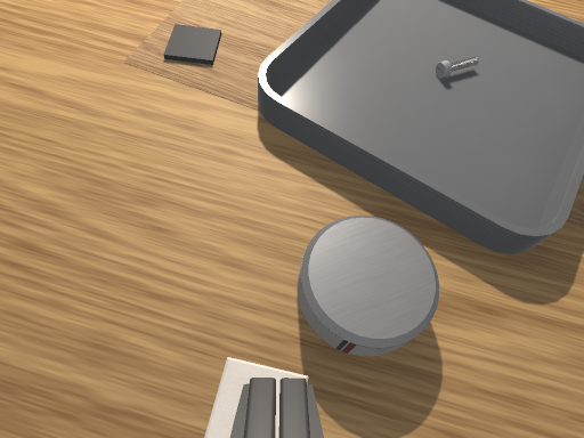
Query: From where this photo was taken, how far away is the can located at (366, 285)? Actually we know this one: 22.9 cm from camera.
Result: 22.9 cm.
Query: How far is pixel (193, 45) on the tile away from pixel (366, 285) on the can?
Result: 28 cm.
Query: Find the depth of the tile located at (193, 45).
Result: 36.5 cm.
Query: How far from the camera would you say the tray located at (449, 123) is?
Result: 34.3 cm.
